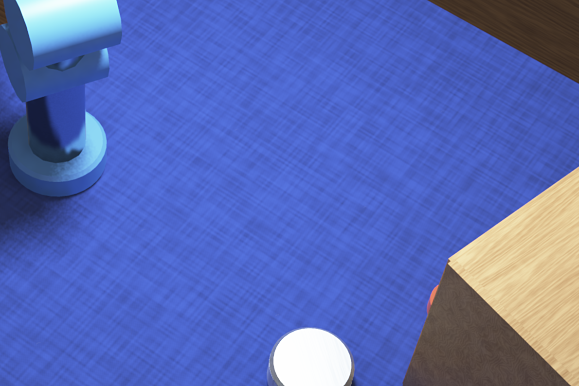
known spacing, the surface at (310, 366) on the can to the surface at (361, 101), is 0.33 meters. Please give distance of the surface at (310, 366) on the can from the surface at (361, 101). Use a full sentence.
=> Measured in 3D, the distance from the surface at (310, 366) on the can to the surface at (361, 101) is 0.33 meters.
